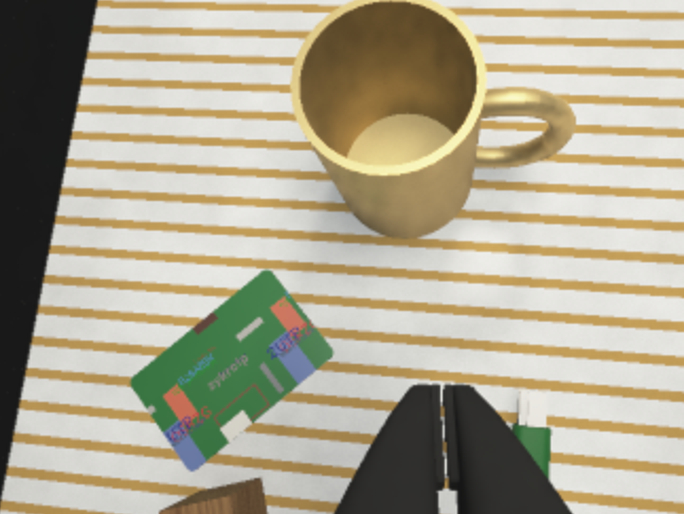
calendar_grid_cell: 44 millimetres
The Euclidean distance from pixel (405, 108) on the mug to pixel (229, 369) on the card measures 150 millimetres.
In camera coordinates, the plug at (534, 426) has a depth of 250 millimetres.
